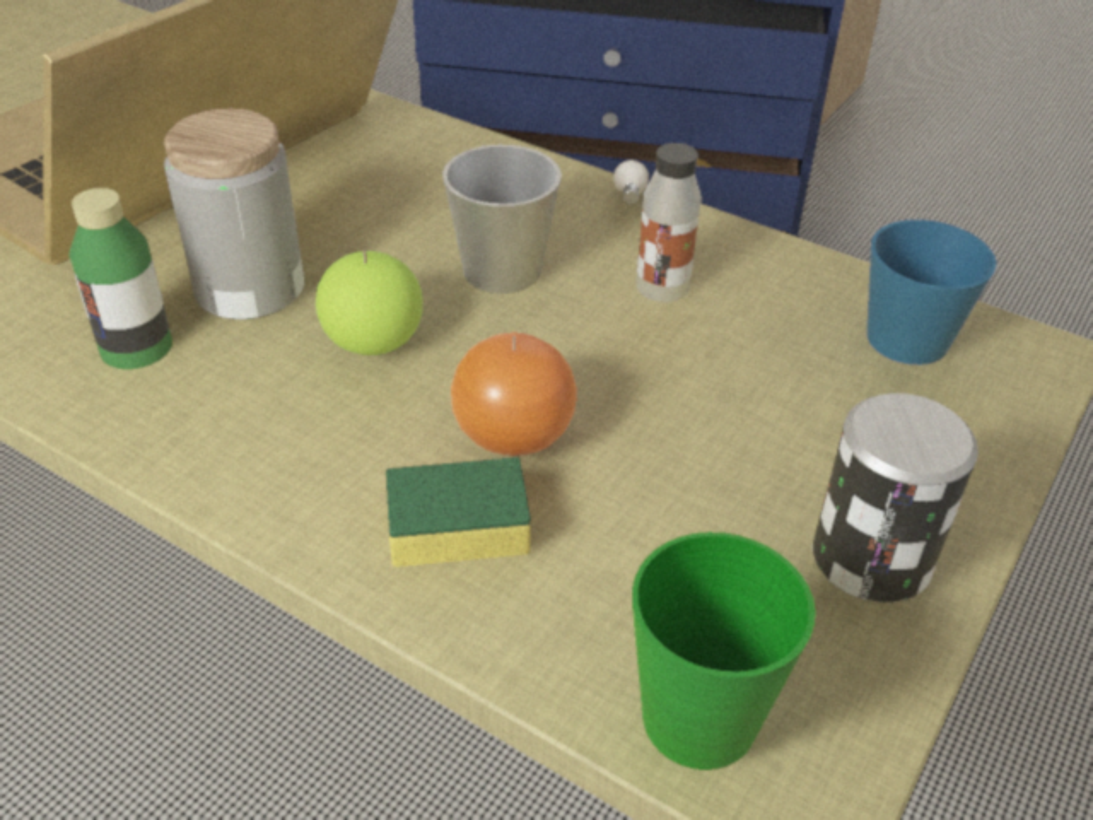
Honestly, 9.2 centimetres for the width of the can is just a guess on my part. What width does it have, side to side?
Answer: 7.1 centimetres.
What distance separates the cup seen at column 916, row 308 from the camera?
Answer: 82.1 centimetres.
